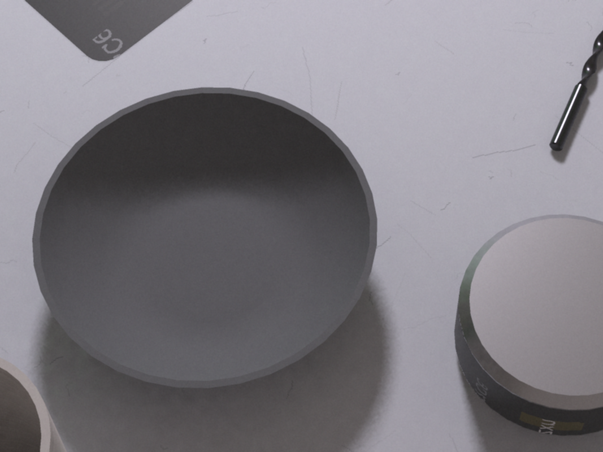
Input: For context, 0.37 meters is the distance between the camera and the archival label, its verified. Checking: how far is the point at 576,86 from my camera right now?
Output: 0.663 meters
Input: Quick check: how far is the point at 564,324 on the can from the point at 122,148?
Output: 0.201 meters
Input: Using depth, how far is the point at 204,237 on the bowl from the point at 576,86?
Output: 0.179 meters
